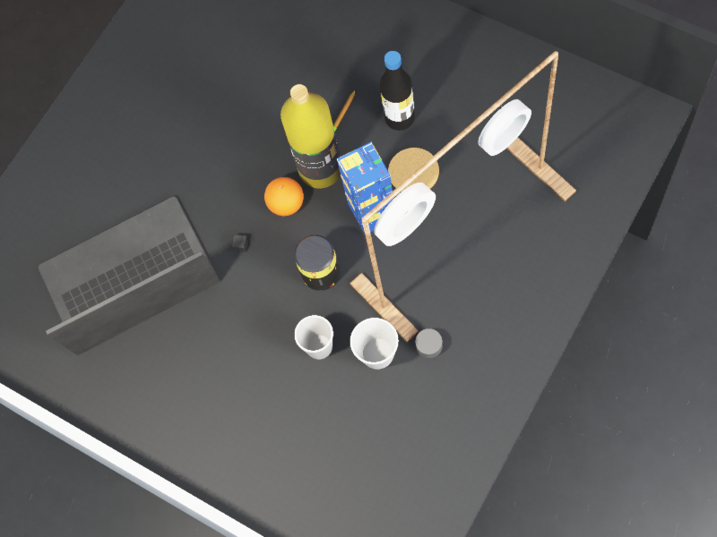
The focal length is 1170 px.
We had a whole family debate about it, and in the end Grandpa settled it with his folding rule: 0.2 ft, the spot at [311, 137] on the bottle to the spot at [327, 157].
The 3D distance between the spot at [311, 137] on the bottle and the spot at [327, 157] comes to 0.2 ft.
